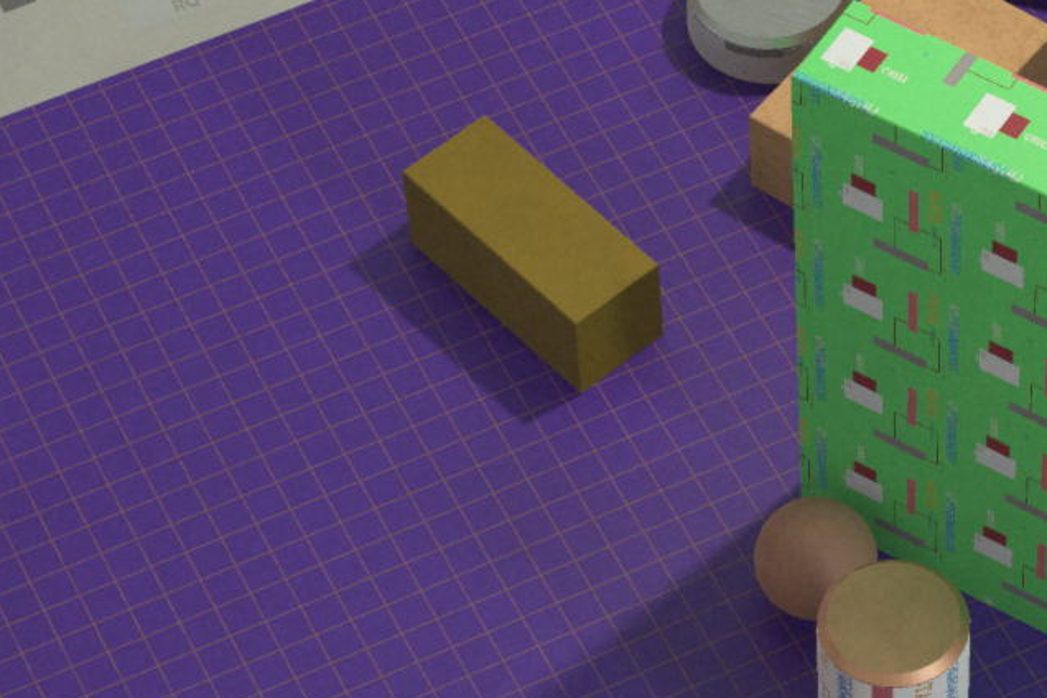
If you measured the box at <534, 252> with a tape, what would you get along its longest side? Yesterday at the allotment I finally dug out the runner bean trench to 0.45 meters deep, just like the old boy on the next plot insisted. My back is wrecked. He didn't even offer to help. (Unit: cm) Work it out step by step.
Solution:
Distance from the camera ≈ 218.4 cm
Edges: (425, 155), (641, 348)
Span in pixels = √((641 − 425)² + (348 − 155)²) = 290 px
Focal length ≈ 4540 px
Physical span = distance from the camera × span in pixels ÷ focal length = 218.4 × 290 ÷ 4540 = 14.0 cm
